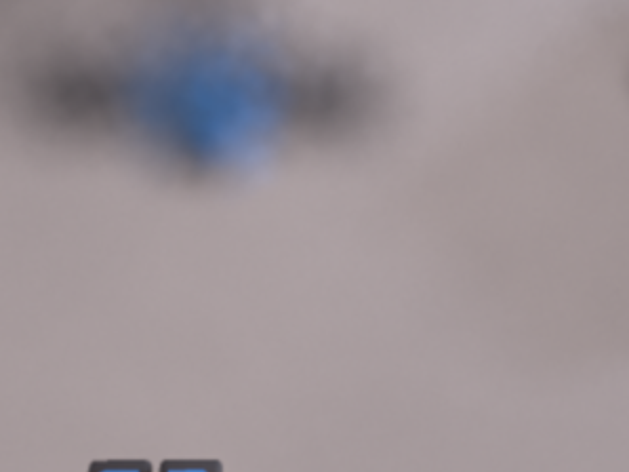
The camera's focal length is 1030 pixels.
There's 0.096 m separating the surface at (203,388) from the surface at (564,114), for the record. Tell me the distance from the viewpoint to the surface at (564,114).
about 0.211 m
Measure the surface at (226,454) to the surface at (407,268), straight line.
about 0.06 m
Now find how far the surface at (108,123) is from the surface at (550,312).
about 0.103 m
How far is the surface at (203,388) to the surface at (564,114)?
0.096 m
